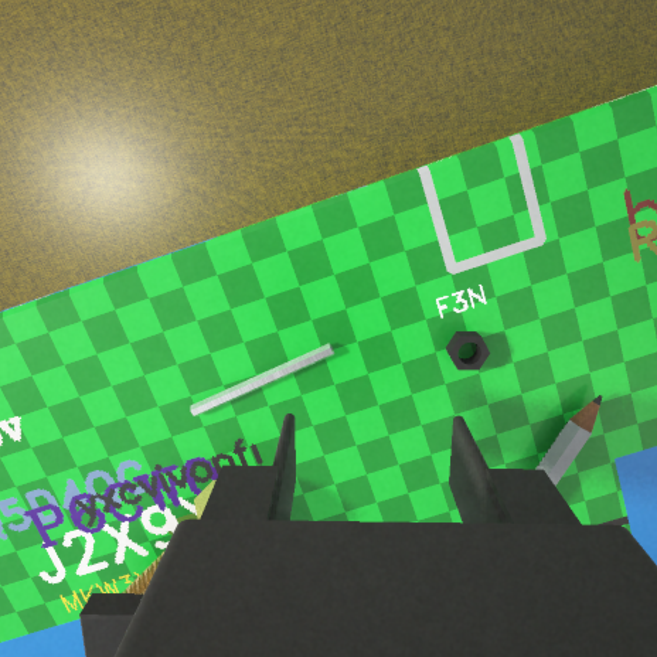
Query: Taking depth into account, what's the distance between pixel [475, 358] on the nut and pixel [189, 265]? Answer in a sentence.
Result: I get 10.8 centimeters.
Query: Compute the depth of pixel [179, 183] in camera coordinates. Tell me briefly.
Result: Estimated at 89.6 centimeters.
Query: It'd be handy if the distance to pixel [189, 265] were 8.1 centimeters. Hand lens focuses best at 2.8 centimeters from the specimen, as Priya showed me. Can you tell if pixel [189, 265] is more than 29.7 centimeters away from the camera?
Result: No.
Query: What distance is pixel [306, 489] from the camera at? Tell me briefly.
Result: 20.9 centimeters or so.
